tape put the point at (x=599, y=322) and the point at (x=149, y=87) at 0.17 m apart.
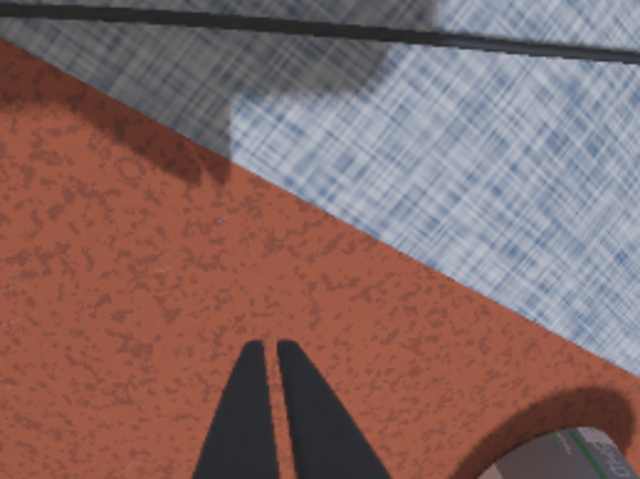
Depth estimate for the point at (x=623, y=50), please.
Approximately 0.17 m.
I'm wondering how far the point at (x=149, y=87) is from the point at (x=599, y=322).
0.17 m.
